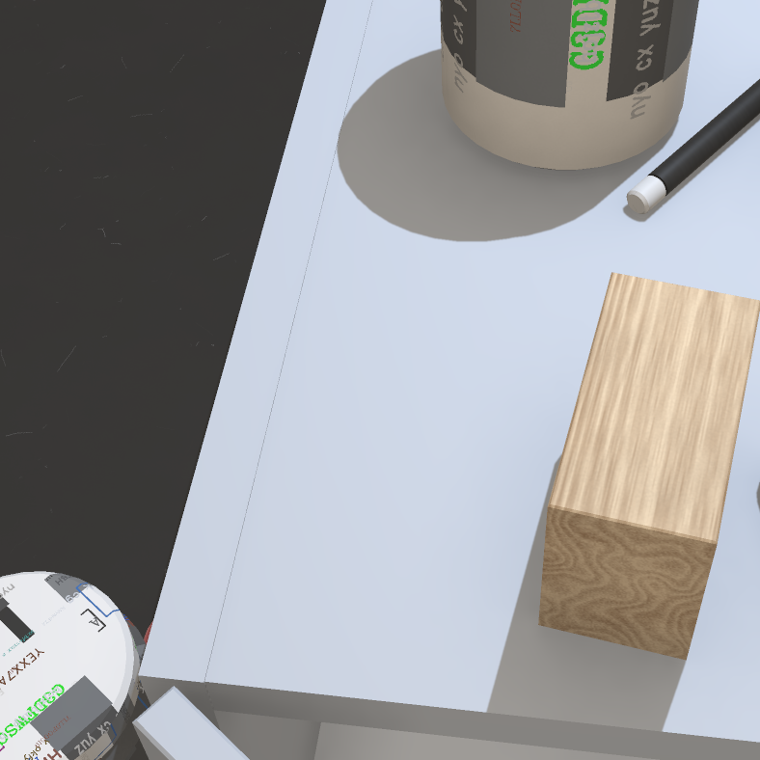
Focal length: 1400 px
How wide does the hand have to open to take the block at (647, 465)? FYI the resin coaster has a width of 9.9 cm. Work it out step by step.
Depth ≈ 33.3 cm
Edge pixels: (563, 448), (727, 481)
Size in the image = √((727 − 563)² + (481 − 448)²) = 167 px
True size = depth × size in the image / focal length = 33.3 × 167 / 1400 = 4.0 cm
